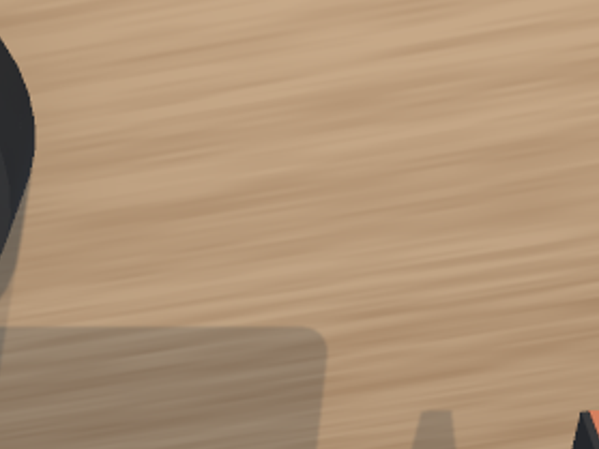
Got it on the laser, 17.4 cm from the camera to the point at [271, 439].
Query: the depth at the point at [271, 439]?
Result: 17.4 cm
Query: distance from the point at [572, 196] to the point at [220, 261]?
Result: ~5.3 cm
